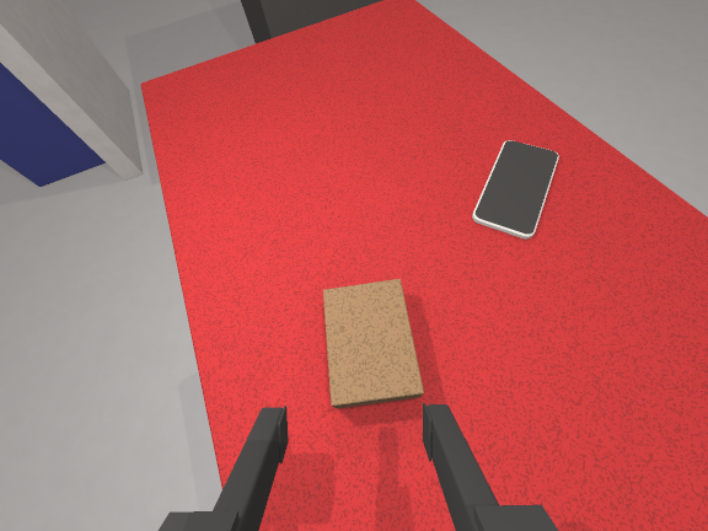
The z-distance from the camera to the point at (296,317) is 34 centimetres.
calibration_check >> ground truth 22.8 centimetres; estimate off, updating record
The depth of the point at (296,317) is 22.8 centimetres.
